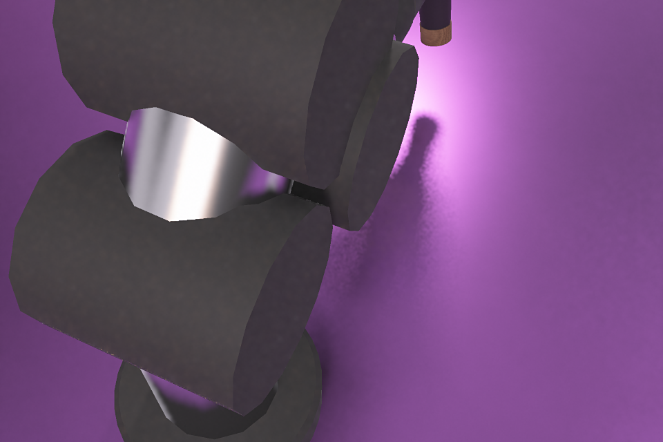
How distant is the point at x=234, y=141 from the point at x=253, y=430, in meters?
~0.217 m
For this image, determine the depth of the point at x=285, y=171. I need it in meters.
~0.258 m
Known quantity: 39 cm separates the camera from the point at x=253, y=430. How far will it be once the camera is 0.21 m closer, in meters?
0.18 m
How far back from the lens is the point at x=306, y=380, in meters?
~0.411 m
